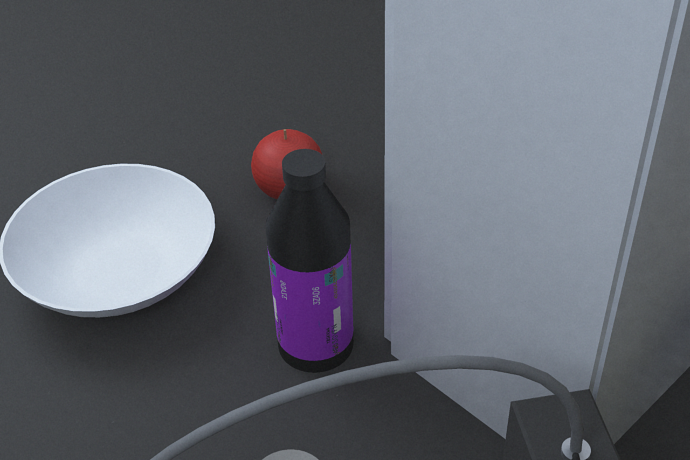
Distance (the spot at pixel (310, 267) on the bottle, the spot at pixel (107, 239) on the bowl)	27.1 centimetres
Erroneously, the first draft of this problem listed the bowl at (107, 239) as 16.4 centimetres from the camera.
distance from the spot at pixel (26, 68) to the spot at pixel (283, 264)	54.2 centimetres
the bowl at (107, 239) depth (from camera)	93.2 centimetres
